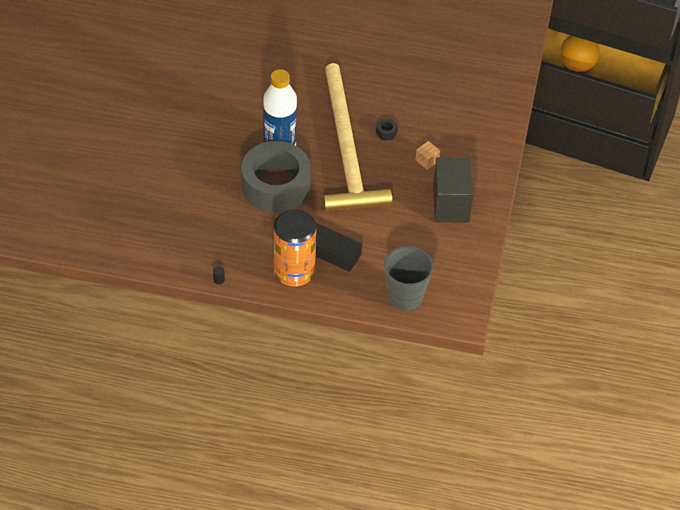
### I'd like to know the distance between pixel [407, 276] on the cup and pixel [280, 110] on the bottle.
Roughly 1.1 ft.

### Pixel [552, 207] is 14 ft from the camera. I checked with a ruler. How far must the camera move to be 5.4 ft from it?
It works out to 8.6 ft.

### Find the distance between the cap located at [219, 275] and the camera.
That's 10 ft.

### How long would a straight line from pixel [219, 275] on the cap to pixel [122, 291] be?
3.5 ft

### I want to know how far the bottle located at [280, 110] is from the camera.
The camera is 10.3 ft from the bottle located at [280, 110].

